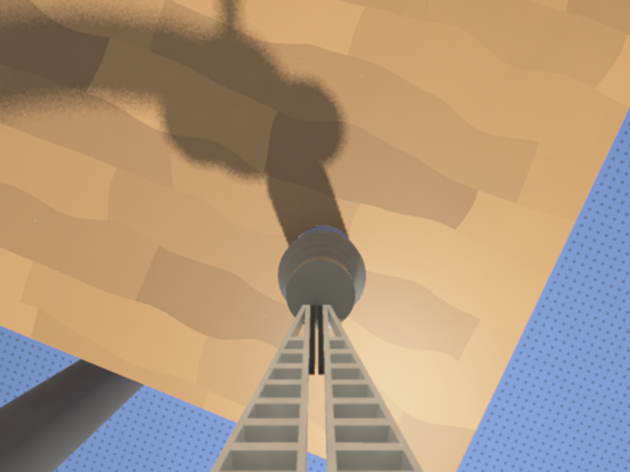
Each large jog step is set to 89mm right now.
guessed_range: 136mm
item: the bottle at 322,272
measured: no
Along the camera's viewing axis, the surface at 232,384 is 295mm out.
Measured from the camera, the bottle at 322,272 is 145mm away.
